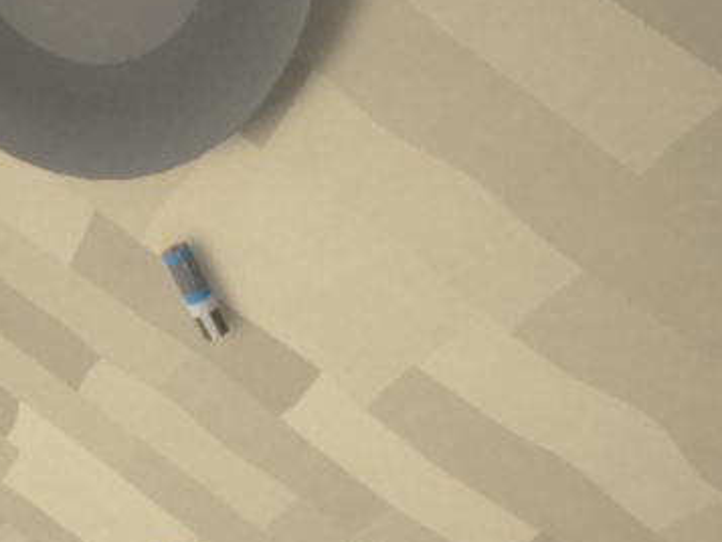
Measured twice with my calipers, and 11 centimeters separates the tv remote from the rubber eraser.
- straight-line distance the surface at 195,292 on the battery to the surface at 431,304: 11 centimeters
